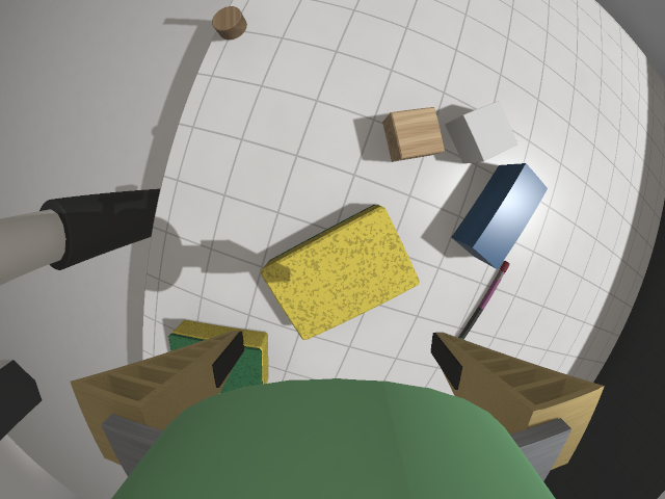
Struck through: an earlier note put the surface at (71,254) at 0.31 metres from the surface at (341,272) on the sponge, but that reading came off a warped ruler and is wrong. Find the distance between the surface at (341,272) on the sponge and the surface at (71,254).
0.317 metres
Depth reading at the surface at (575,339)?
0.288 metres
